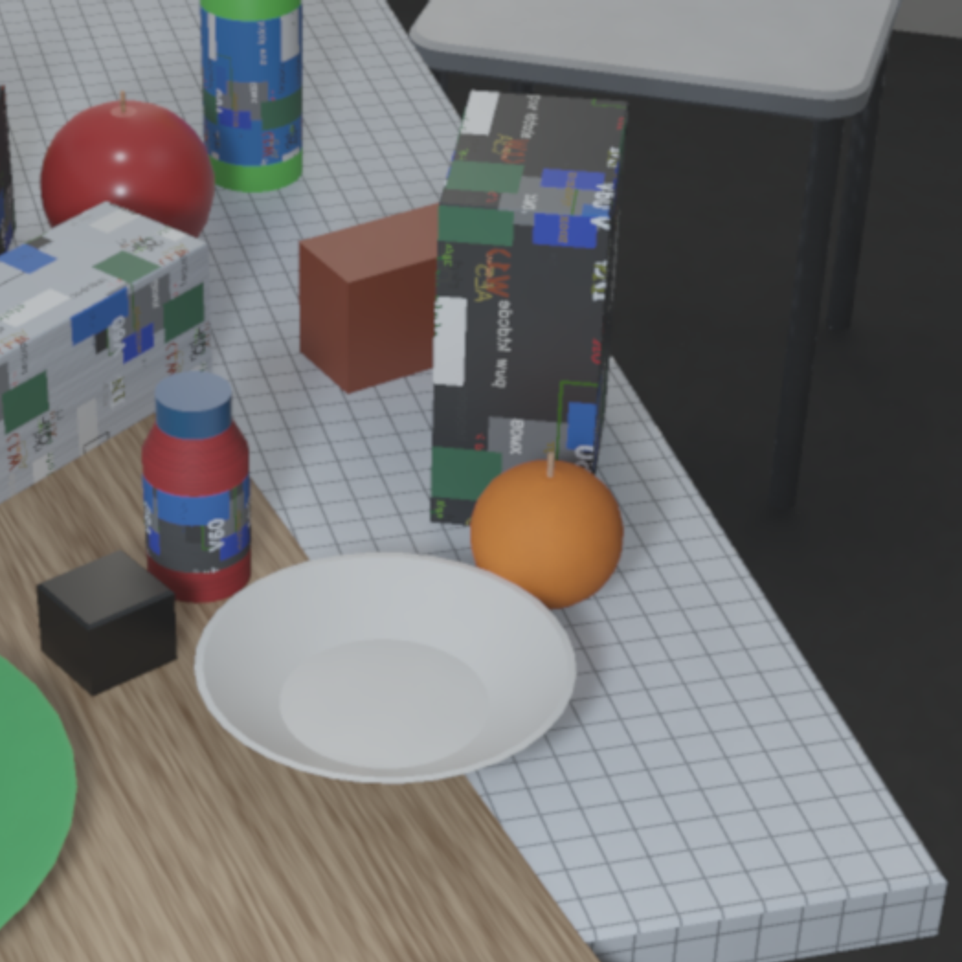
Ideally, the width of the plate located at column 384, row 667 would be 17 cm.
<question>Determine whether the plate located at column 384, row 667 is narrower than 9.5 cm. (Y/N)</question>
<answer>N.</answer>
